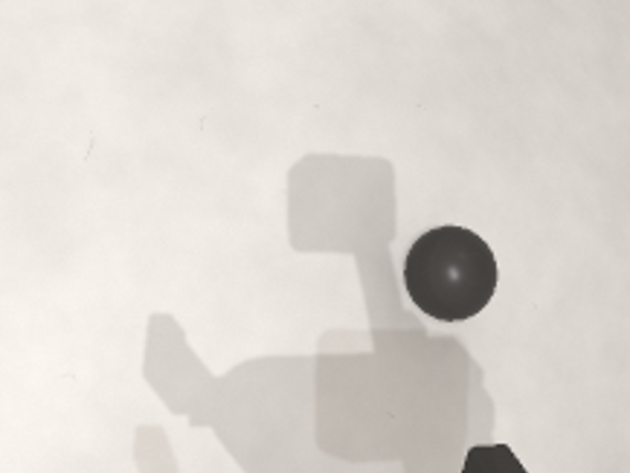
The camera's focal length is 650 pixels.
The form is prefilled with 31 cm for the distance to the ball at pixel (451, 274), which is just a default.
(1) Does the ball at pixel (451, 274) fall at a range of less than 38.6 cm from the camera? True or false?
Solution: True.
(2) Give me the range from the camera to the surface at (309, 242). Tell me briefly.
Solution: Maybe 29.1 cm.
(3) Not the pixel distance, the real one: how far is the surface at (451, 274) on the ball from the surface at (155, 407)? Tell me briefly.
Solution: 13.6 cm
